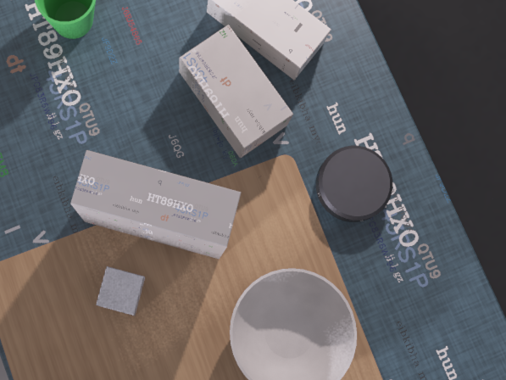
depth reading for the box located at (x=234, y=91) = 1.31 metres
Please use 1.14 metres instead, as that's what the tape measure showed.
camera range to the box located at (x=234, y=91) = 1.14 metres
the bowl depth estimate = 1.14 metres
